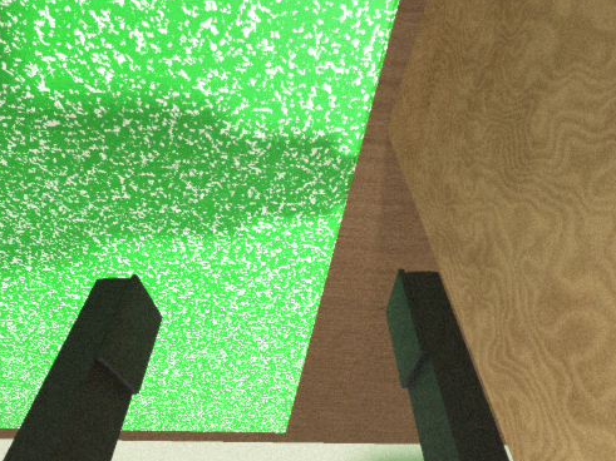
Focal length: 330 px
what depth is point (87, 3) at Around 9cm
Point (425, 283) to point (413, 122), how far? Around 79.9cm
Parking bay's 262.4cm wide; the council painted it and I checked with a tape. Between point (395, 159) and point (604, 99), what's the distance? Around 76.1cm
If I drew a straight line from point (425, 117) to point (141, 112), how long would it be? Around 73.2cm
